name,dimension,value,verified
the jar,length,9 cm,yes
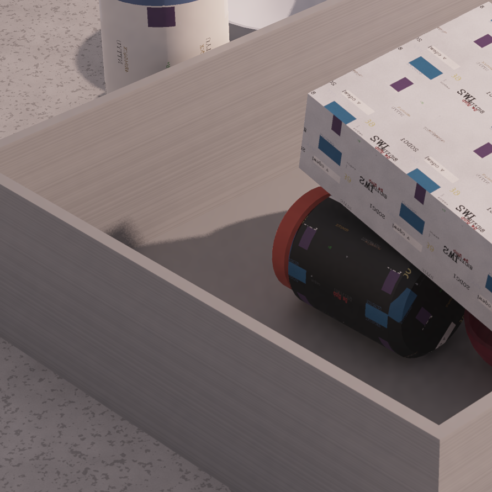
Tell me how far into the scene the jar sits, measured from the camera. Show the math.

Actual size = 9.0 cm (as stated)
Edge pixels: (282, 219), (435, 348)
Apparent size = sqrt((435 - 282)^2 + (348 - 219)^2) = 200 px
Focal length: about 1960 px
Depth = focal length * actual size / apparent size = 1960 * 9.0 / 200 = 88.2 cm
